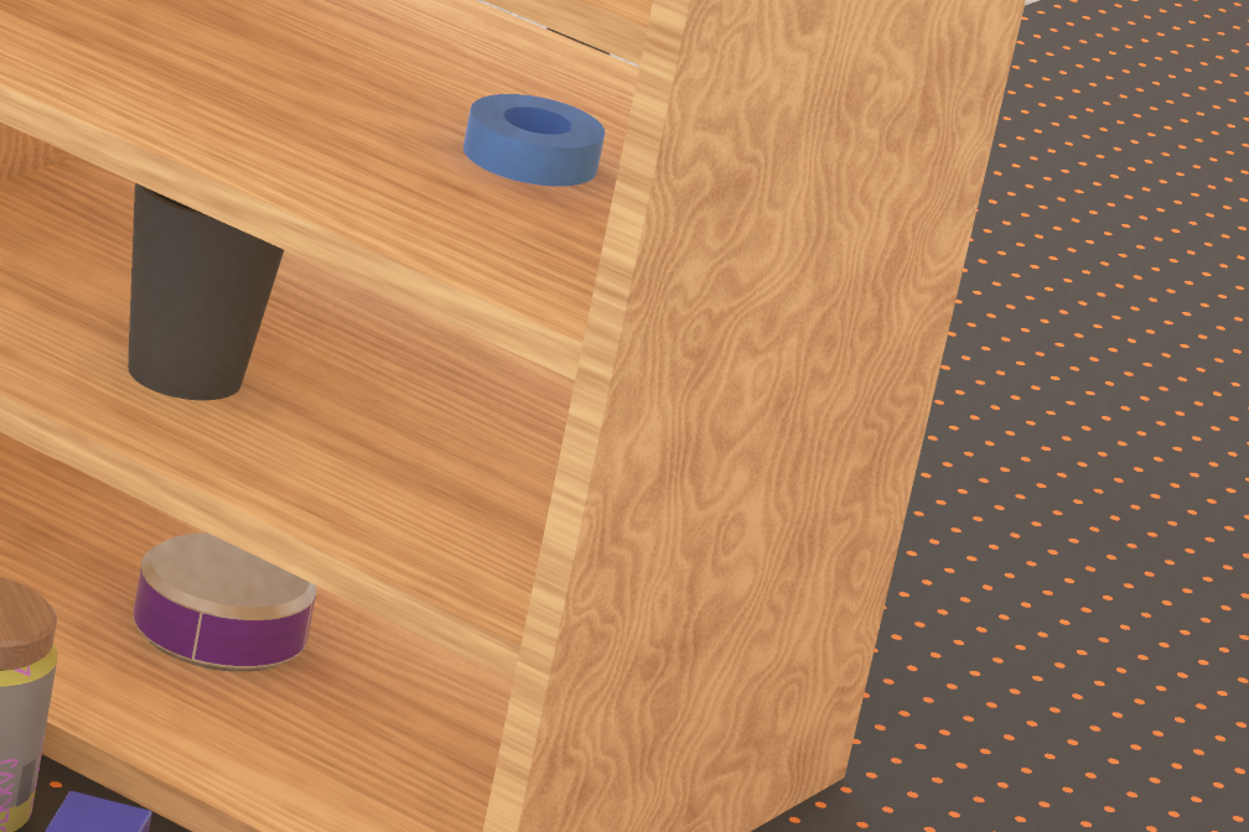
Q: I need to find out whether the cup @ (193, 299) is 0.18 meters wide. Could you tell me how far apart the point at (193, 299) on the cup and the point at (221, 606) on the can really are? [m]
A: 0.17
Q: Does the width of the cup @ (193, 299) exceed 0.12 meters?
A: No
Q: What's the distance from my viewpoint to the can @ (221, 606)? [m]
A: 2.5
